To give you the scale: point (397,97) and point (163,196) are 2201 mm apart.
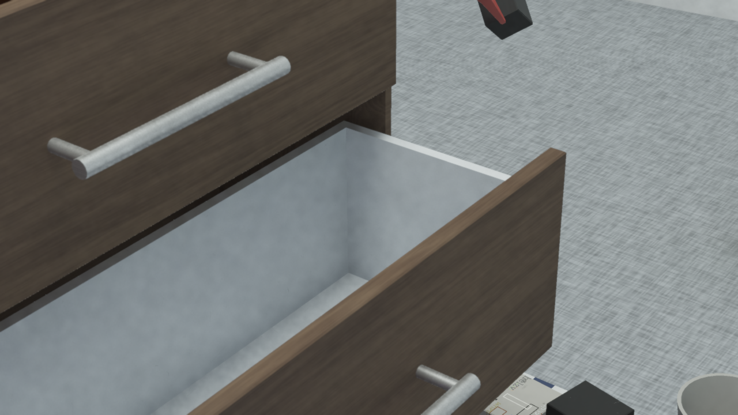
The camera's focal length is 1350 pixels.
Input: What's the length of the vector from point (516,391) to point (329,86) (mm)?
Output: 288
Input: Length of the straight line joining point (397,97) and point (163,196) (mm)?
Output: 2201
